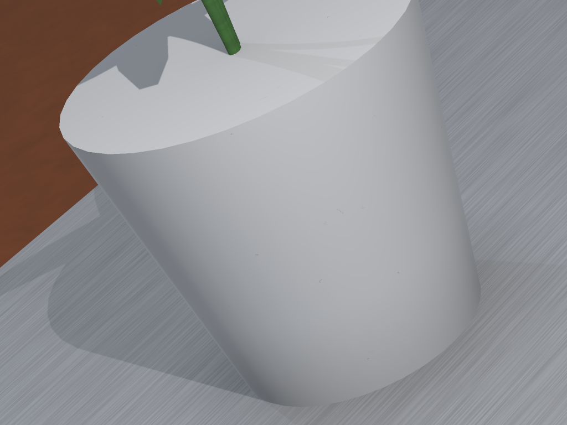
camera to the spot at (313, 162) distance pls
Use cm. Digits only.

73.2

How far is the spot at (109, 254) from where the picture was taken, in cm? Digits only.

97.6

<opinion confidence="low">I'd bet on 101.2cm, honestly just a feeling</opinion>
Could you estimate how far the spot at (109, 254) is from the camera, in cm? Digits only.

97.6

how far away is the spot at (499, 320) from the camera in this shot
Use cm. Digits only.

79.4

